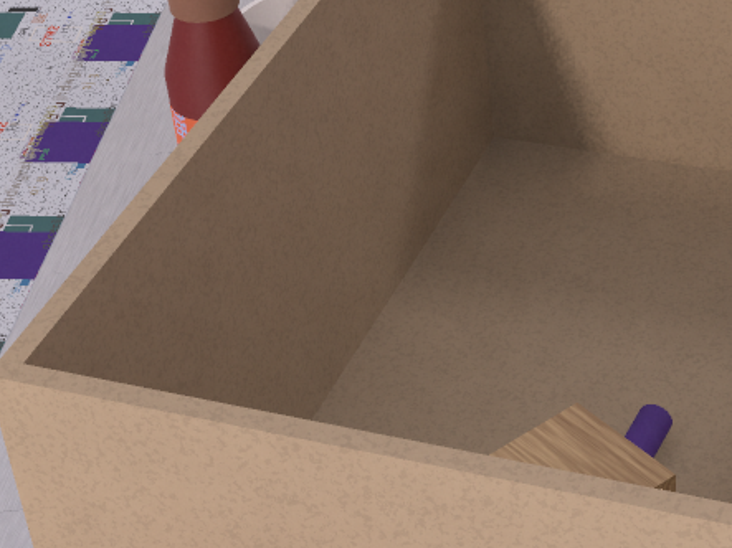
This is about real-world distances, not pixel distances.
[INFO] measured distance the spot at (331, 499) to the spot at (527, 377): 0.271 metres
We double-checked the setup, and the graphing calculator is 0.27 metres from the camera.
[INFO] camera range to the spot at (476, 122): 1.056 metres
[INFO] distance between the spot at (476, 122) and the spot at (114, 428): 0.398 metres
